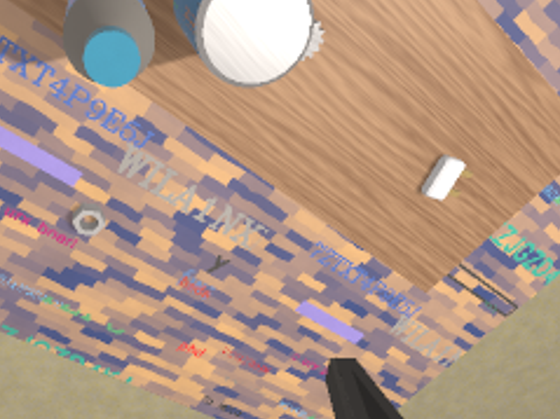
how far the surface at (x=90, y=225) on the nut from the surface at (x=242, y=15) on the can 10 in.
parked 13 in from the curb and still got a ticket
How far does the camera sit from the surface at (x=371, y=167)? 21 in.
